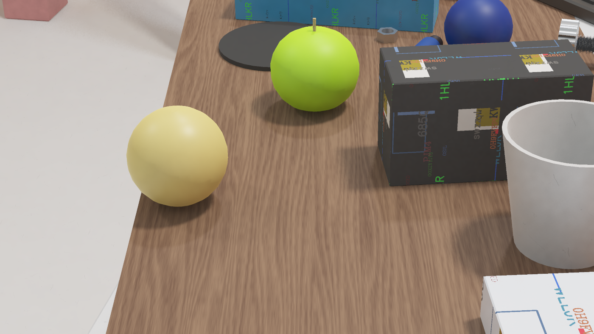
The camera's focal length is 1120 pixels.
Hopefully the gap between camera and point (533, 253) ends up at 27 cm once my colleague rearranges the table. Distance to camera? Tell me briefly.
The camera sees point (533, 253) at a depth of 68.5 cm.

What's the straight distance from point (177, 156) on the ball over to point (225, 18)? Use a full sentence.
From point (177, 156) on the ball to point (225, 18) it is 35.4 cm.

